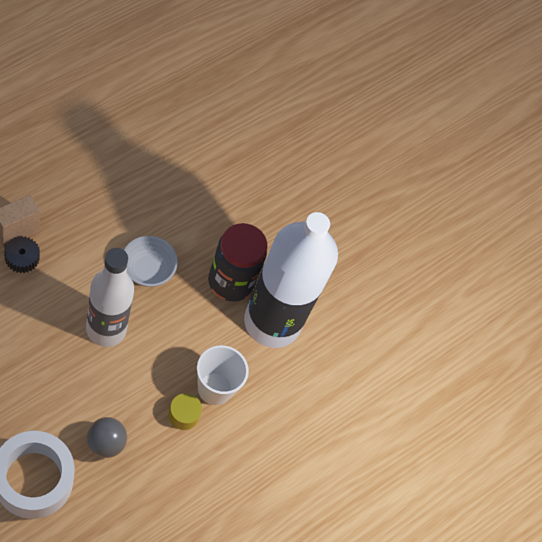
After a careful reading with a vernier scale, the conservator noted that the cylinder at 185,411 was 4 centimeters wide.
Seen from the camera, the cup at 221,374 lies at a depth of 157 centimeters.
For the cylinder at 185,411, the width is 4 centimeters.
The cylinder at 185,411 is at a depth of 152 centimeters.
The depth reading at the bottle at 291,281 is 143 centimeters.
